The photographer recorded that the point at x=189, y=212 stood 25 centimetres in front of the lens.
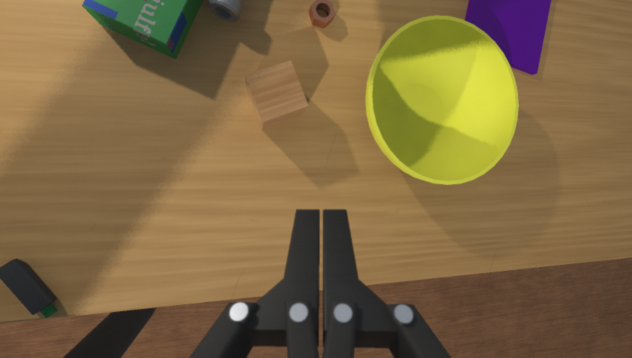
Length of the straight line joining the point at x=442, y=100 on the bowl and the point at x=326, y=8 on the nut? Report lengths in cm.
14.2 centimetres
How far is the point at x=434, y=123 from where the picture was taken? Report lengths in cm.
29.4 centimetres
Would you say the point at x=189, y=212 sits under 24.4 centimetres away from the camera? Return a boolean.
False
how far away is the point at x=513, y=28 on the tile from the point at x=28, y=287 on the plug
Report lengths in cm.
49 centimetres
